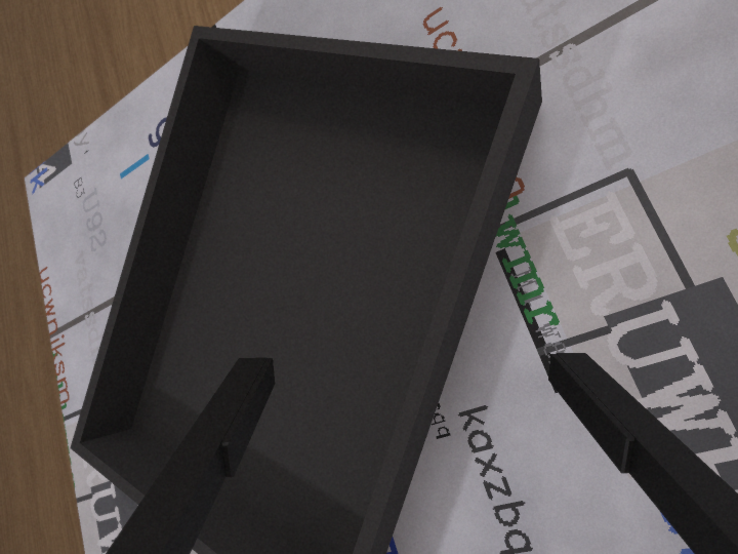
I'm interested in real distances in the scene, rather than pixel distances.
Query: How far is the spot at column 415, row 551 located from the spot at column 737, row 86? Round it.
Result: I get 0.27 m.
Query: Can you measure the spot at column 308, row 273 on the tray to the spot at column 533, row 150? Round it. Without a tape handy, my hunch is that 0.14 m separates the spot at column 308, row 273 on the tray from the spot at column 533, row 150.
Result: My estimate is 0.15 m.
